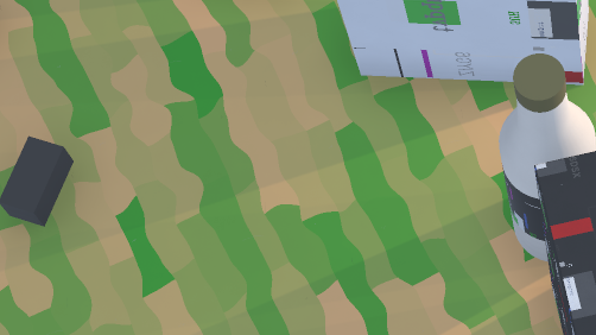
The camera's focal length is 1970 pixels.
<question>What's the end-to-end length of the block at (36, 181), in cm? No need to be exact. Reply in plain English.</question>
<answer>It comes to about 6 cm.</answer>
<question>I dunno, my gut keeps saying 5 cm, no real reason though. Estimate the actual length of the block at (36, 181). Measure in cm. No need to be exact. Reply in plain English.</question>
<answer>Around 6 cm long.</answer>
